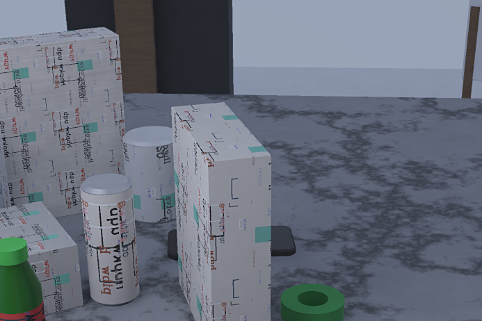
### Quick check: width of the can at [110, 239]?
0.051 m.

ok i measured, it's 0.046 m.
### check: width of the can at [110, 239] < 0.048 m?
Yes.

